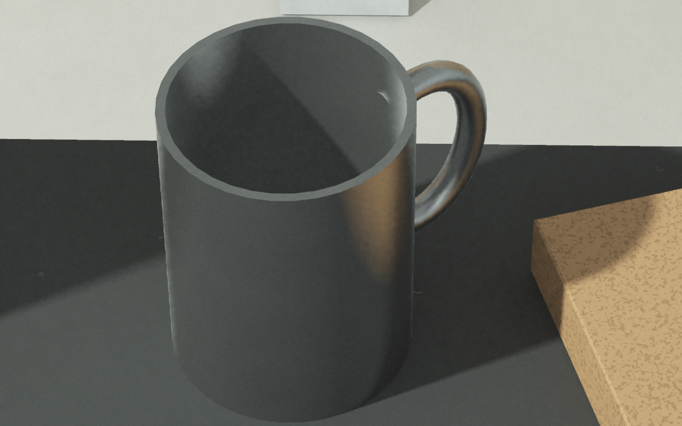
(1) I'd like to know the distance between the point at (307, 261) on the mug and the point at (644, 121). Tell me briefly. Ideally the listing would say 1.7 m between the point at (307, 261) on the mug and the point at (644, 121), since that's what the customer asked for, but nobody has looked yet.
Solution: They're about 1.442 m apart.
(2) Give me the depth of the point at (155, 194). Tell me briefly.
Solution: It's about 0.95 m away.
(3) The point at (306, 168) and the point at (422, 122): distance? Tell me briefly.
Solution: That's roughly 1.342 m.
